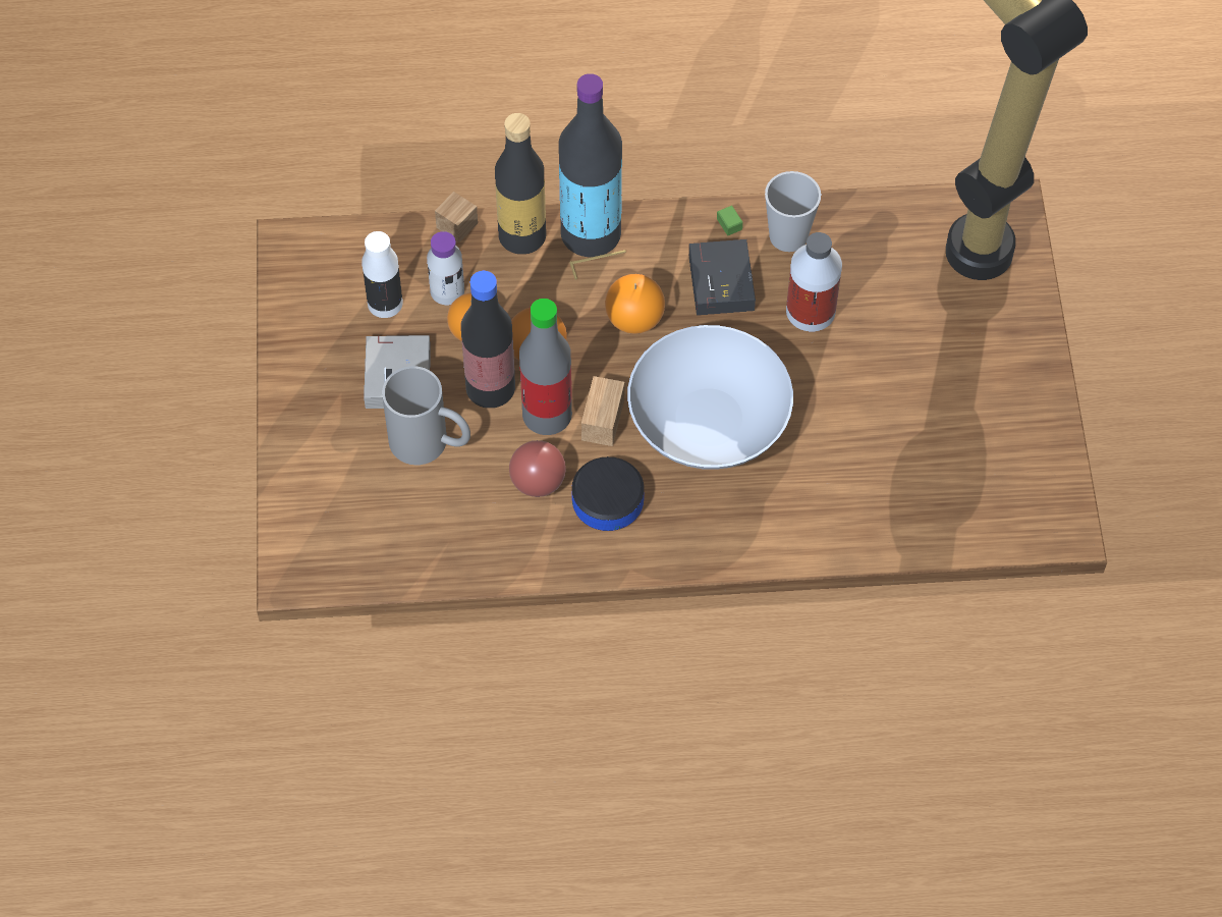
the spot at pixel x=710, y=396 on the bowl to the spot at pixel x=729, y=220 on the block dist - 0.25 meters
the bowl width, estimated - 0.19 meters
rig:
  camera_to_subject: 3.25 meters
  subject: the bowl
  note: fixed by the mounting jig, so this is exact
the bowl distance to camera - 3.25 meters
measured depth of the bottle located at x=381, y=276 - 3.23 meters
